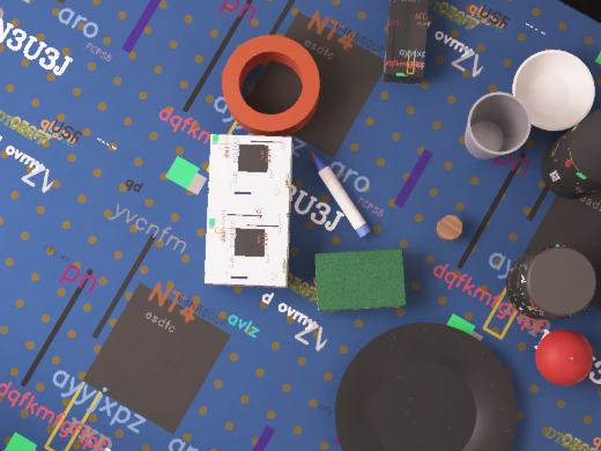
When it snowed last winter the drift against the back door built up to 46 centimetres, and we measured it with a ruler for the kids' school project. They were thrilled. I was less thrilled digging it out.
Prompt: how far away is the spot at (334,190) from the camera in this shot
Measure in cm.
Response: 128.4 centimetres

